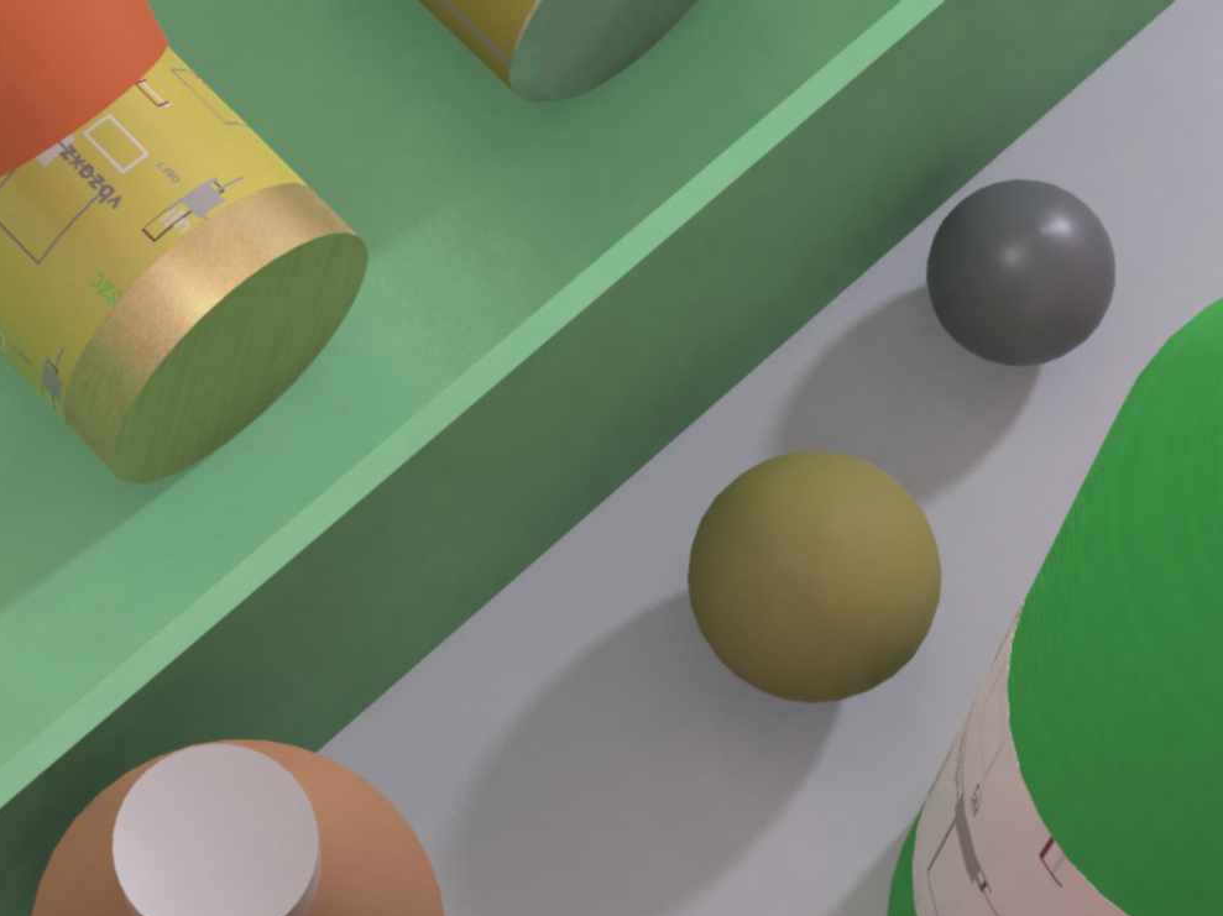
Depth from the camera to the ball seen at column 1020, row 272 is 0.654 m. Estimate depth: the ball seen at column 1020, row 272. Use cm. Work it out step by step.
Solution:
Distance ≈ 65.4 cm (your figure)
No estimate is needed, so the answer is 65.4 cm.
